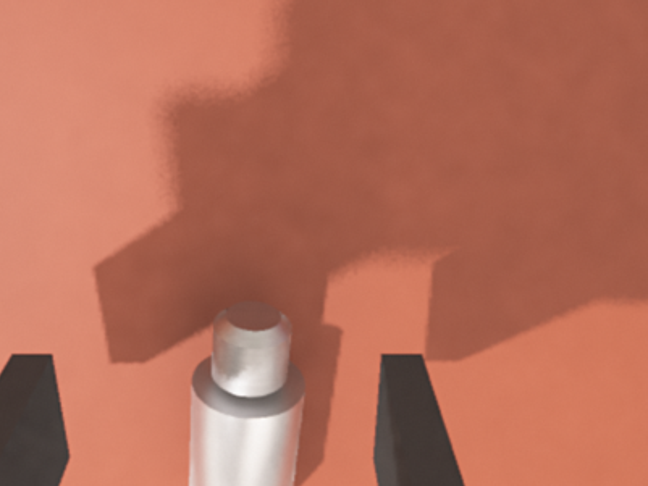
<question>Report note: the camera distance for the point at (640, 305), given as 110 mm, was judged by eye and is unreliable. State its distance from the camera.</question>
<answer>About 138 mm.</answer>
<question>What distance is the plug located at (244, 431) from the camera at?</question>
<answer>About 120 mm.</answer>
